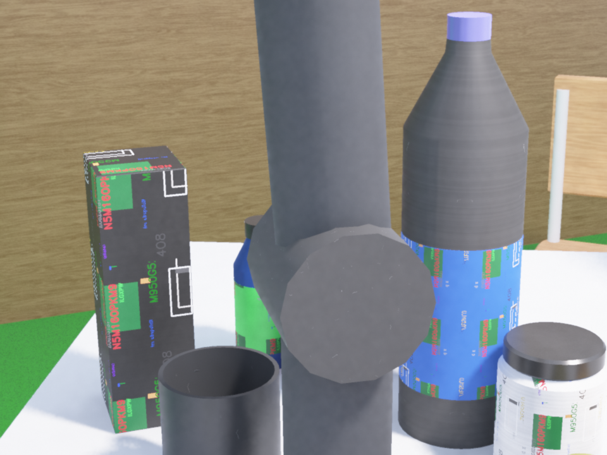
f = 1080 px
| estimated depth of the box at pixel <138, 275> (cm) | 78.9 |
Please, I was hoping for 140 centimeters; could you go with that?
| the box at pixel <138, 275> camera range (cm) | 78.9 |
